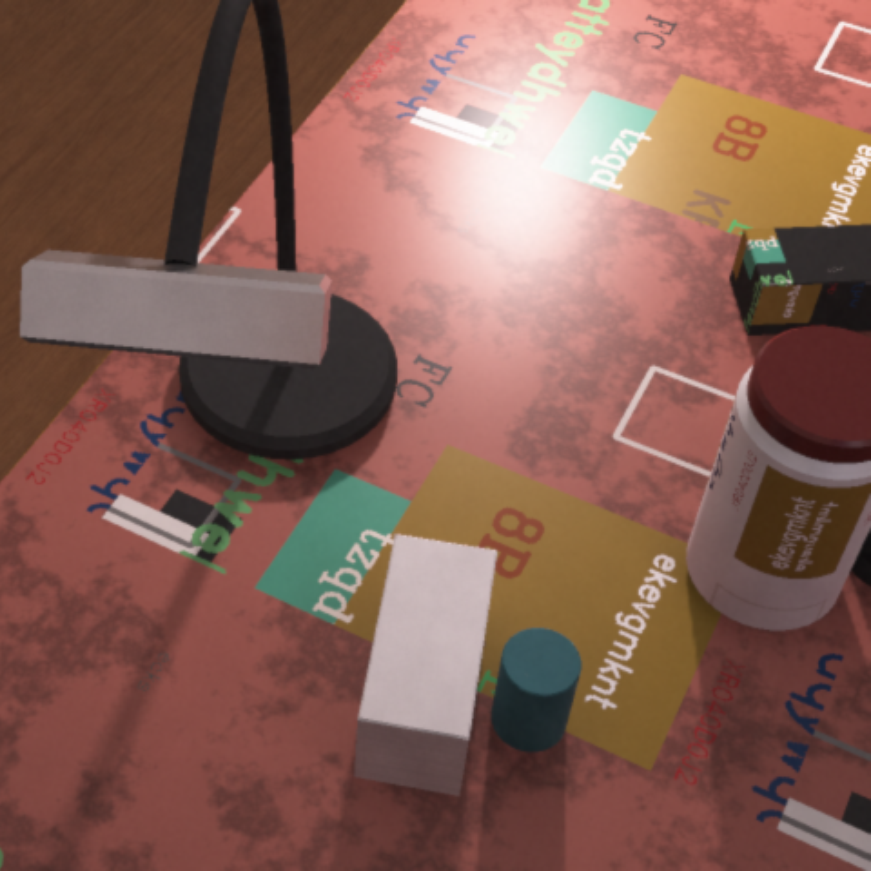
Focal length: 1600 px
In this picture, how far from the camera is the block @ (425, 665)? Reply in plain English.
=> The camera sees the block @ (425, 665) at a depth of 70.2 centimeters.
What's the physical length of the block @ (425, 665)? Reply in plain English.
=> The overall length of the block @ (425, 665) works out to 11.1 centimeters.
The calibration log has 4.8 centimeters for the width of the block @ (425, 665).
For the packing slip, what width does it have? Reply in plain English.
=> The span of the block @ (425, 665) from edge to edge is 4.8 centimeters.
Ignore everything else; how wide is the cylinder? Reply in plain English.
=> The physical width of the cylinder comes out to 3.3 centimeters.
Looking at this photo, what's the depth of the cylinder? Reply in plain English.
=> The distance between the lens and the cylinder is 70.2 centimeters.
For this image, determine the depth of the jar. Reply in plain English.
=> The distance between the lens and the jar is 69.4 centimeters.
